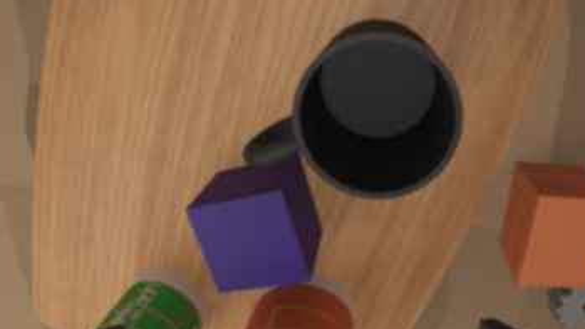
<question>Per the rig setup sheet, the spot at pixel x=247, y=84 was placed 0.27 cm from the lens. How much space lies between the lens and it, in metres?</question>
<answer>That 0.27 cm doesn't fit this picture. I'd estimate 0.271 meters.</answer>
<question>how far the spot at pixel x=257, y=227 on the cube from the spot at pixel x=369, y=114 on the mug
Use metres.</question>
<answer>~0.087 meters</answer>
